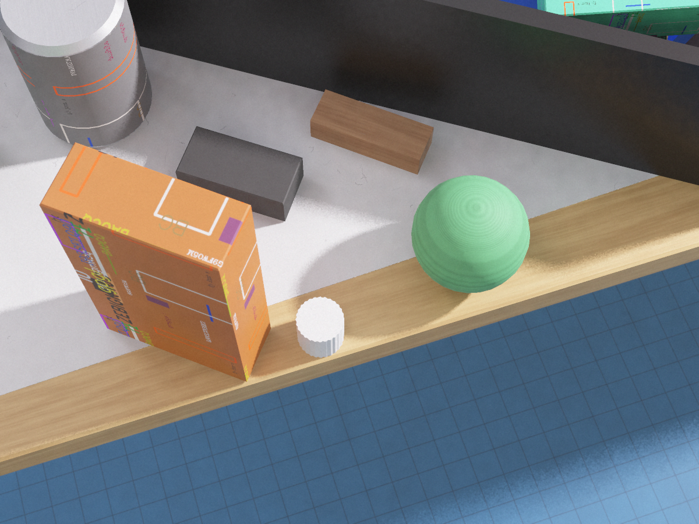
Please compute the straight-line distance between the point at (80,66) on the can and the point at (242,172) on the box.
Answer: 11.6 cm
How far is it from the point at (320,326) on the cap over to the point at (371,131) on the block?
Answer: 13.9 cm
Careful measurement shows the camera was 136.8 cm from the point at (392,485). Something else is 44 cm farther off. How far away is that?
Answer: 180.8 cm
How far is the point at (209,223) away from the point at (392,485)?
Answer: 92.5 cm
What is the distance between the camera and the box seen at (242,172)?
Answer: 67.1 cm
